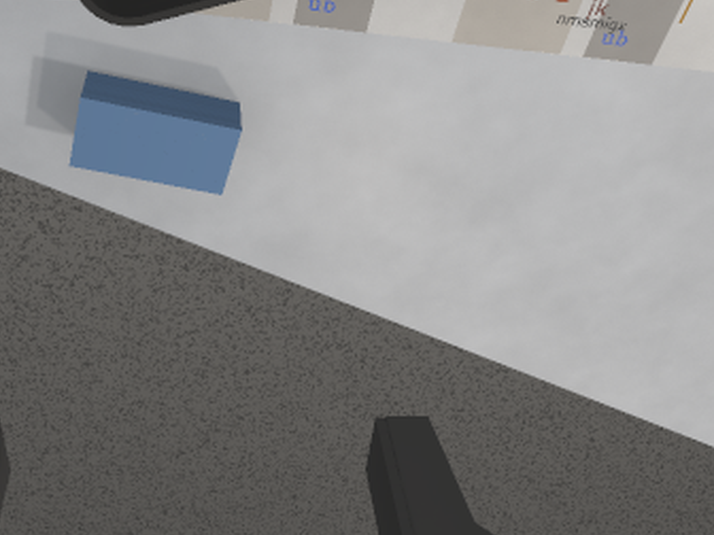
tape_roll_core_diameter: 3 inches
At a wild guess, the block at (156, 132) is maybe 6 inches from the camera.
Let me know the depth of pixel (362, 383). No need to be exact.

67 inches

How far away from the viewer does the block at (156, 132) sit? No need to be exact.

16 inches

